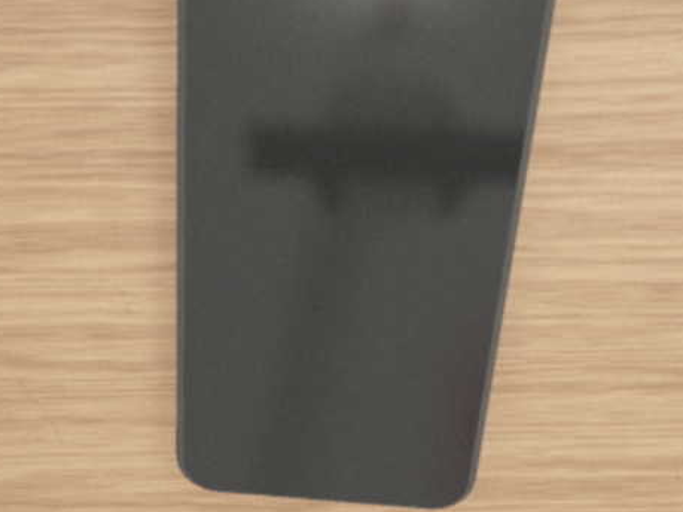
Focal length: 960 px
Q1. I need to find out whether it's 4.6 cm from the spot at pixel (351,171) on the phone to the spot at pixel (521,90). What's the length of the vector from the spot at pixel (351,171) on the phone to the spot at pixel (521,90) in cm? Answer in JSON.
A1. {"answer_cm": 3.8}

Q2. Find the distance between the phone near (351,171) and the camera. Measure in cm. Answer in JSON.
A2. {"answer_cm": 20}

